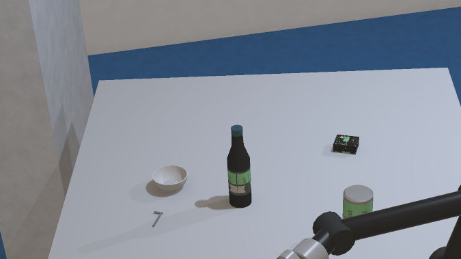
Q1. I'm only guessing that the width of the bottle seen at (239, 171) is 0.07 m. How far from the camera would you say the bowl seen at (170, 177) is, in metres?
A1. 2.66 m.

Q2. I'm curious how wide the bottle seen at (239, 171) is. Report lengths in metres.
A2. 0.06 m.

